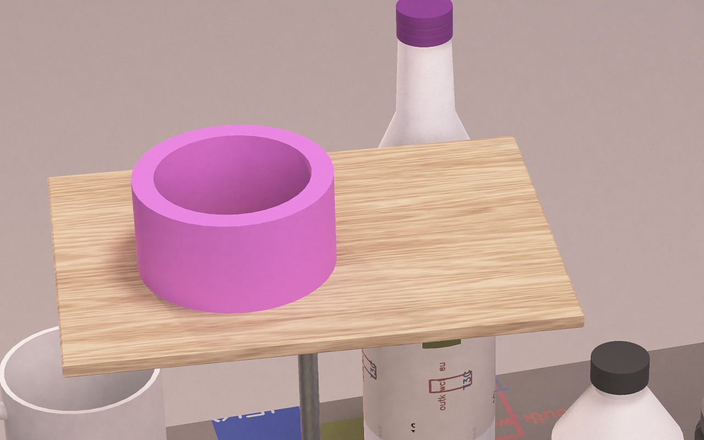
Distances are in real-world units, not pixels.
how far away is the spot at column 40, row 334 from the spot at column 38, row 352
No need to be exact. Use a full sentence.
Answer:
The straight-line distance between the spot at column 38, row 352 and the spot at column 40, row 334 is 1 cm.
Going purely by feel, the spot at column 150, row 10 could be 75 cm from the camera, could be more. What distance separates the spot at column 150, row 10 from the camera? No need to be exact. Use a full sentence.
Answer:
Along the camera's viewing axis, the spot at column 150, row 10 is 419 cm out.
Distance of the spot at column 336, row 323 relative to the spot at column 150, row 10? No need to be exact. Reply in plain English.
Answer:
Straight-line distance, the spot at column 150, row 10 to the spot at column 336, row 323: 298 cm.
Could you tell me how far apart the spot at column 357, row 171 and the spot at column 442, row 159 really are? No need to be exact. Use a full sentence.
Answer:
In the real scene, the spot at column 357, row 171 and the spot at column 442, row 159 are separated by 5 cm, point to point.
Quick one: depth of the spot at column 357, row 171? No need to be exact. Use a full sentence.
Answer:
The depth of the spot at column 357, row 171 is 137 cm.
